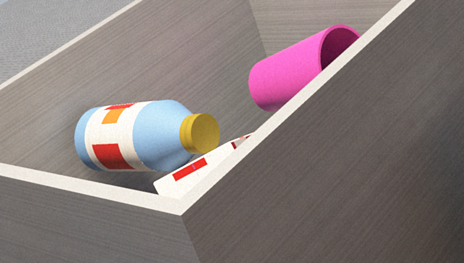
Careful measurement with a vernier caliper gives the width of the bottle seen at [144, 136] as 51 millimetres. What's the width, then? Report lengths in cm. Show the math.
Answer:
Real size: about 5.1 cm, as given
No estimate is needed, so the answer is 5.1 cm.
